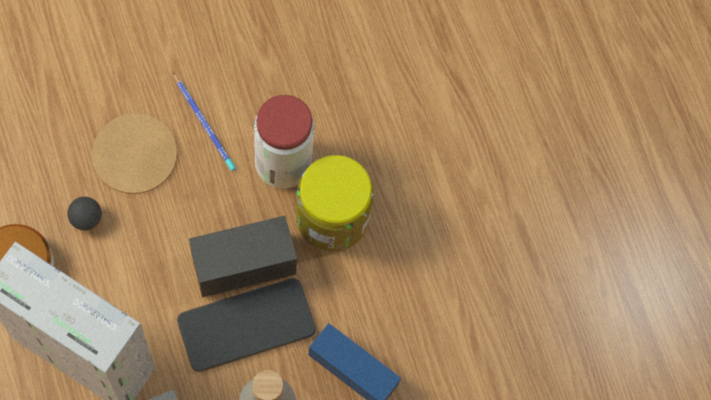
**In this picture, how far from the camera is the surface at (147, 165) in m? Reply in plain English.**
Roughly 1.8 m from the viewpoint.

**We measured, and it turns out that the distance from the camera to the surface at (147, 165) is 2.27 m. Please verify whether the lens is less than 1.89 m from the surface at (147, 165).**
no

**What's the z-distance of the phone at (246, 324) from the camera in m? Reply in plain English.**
That's 2.2 m.

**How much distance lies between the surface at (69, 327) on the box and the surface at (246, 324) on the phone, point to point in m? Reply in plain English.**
Straight line: 0.35 m.

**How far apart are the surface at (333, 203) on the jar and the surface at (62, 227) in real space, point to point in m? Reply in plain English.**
It comes to 0.42 m.

